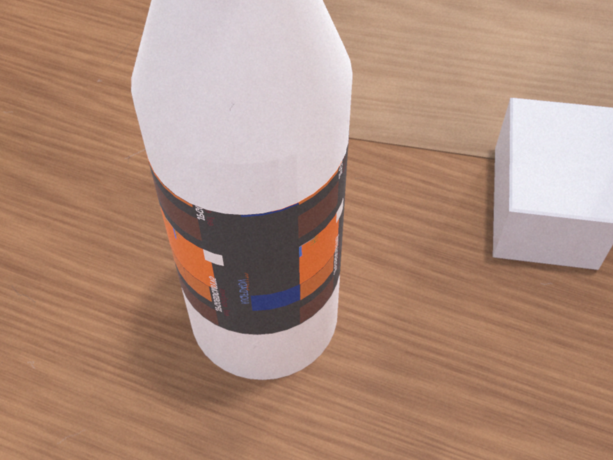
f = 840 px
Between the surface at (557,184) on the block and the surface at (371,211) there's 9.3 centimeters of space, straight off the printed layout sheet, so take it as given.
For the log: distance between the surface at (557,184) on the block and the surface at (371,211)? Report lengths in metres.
I'll go with the given 0.093 m.
